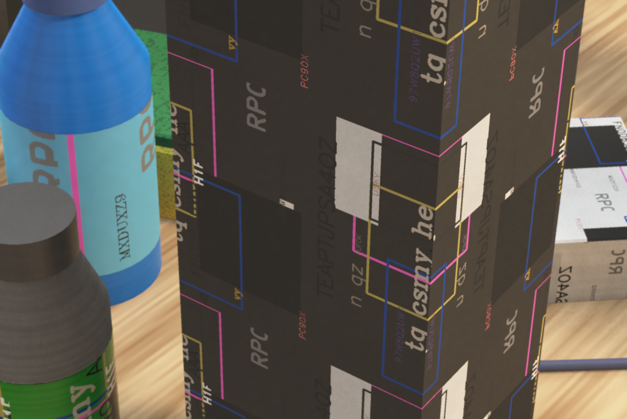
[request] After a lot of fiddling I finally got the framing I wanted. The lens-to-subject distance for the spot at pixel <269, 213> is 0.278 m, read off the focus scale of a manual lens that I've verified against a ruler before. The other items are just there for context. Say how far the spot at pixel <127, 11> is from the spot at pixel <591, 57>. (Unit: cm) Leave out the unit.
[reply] 16.1
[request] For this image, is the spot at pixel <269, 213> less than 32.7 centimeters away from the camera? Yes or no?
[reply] yes
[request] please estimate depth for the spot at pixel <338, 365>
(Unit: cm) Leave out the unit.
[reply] 28.7
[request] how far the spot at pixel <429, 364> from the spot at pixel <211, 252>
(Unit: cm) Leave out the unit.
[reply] 4.8
